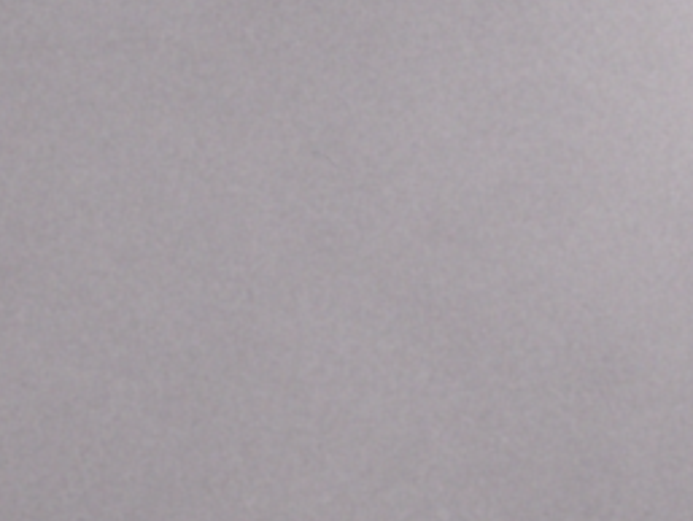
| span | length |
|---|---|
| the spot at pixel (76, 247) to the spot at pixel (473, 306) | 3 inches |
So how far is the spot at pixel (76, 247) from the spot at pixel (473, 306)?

3 inches

